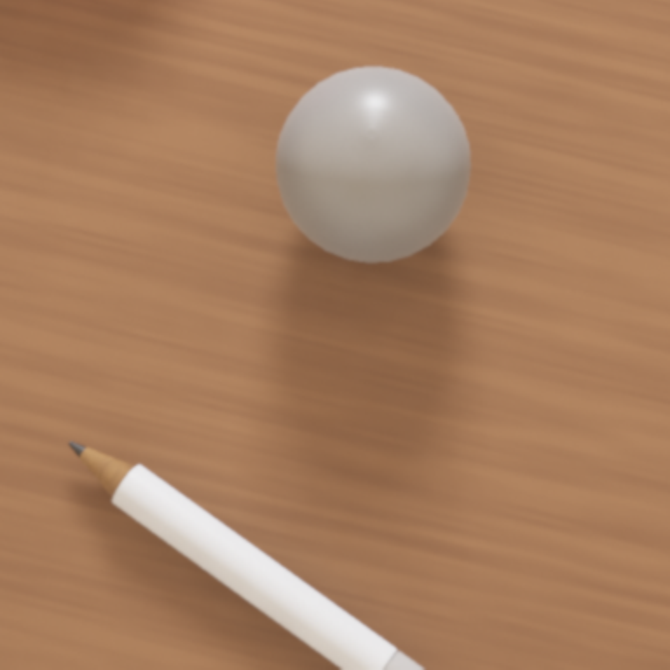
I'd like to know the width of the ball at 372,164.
6.5 cm

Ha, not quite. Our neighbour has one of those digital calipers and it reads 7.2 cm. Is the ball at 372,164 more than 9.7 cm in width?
no

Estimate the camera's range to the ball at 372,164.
74 cm

